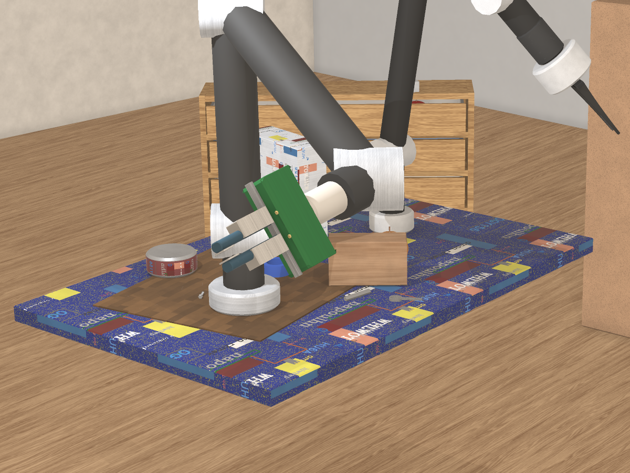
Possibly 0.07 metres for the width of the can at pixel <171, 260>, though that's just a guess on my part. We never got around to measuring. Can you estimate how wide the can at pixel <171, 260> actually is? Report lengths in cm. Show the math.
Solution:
Depth ≈ 270.3 cm
Endpoints: (146, 260), (197, 260)
Span in the image = 197 - 146 = 51 px
Focal length ≈ 1630 px
Physical span = depth × span in the image / focal length = 270.3 × 51 / 1630 = 8.5 cm
